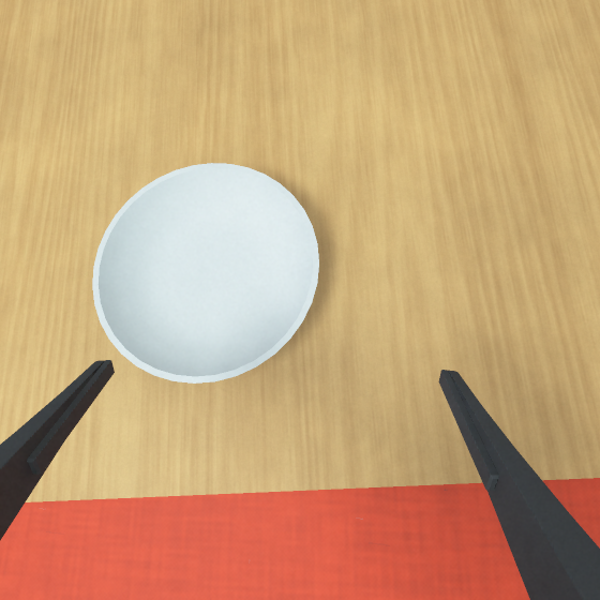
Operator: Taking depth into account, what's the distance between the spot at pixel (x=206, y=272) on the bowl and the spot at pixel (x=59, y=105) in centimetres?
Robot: 15.6 centimetres
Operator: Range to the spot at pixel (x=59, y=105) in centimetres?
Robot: 25 centimetres
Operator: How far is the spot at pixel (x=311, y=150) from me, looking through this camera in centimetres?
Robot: 22.6 centimetres
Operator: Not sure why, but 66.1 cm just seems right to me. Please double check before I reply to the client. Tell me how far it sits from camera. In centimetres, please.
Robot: 22.6 centimetres
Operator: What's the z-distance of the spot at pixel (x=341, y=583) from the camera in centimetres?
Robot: 17.2 centimetres
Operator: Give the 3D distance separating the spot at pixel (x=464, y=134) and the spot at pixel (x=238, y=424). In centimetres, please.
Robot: 19.7 centimetres
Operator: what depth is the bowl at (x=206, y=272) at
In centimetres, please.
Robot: 20.8 centimetres
